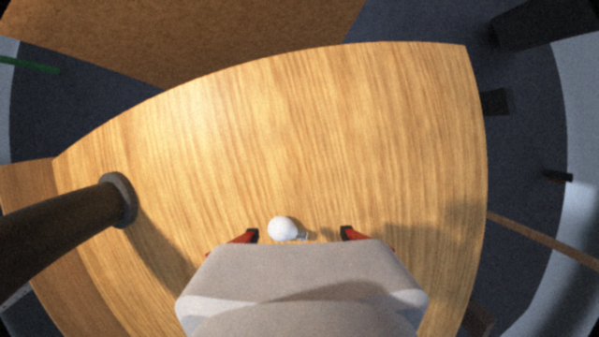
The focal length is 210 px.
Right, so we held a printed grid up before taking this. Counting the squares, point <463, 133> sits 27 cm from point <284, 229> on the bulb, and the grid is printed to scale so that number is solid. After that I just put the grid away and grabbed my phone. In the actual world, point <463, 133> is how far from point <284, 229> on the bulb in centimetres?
27 centimetres
